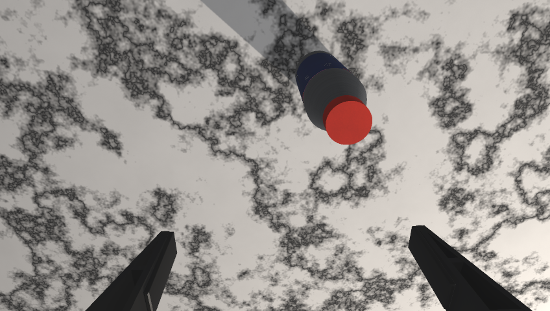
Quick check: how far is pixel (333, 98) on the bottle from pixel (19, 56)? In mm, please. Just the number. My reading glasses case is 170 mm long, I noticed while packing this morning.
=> 319
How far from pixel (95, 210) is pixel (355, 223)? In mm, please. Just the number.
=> 327
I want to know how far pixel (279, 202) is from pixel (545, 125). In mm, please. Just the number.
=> 316
